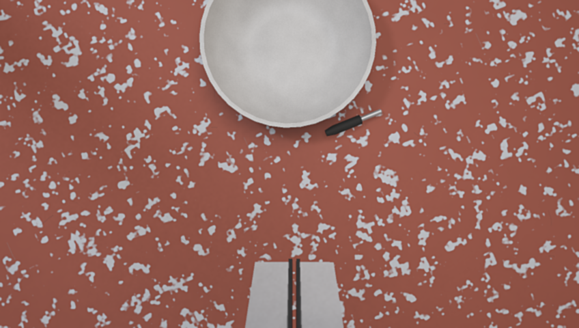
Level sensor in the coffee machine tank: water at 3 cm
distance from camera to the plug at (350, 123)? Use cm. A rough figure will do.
33 cm

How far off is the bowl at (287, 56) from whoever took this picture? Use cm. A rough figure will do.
34 cm

